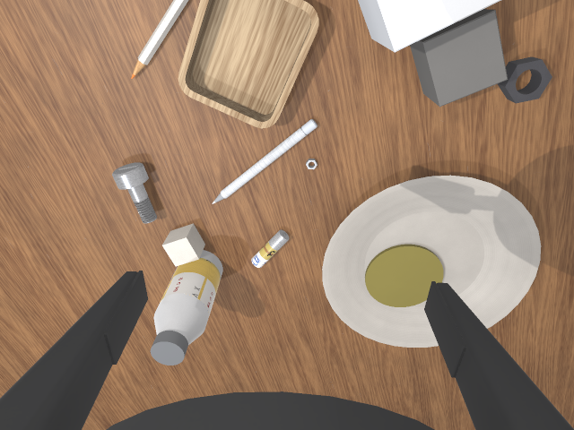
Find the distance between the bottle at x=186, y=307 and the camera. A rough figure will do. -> 36 centimetres
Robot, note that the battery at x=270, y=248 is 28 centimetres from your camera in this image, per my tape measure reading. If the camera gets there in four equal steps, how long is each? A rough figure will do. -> 7 centimetres
